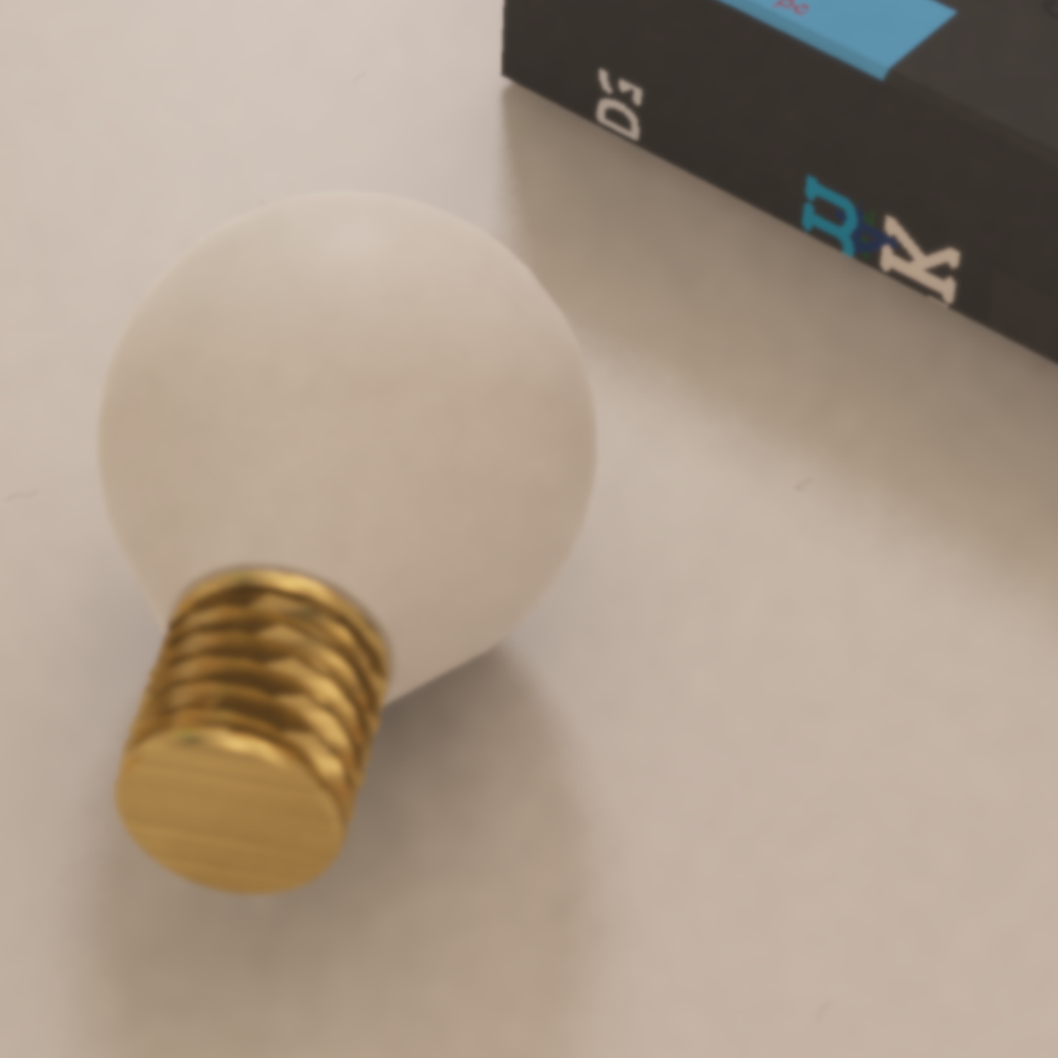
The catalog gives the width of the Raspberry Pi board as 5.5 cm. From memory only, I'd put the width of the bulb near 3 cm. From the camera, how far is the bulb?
Around 29.3 cm

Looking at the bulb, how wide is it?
Around 3.4 cm

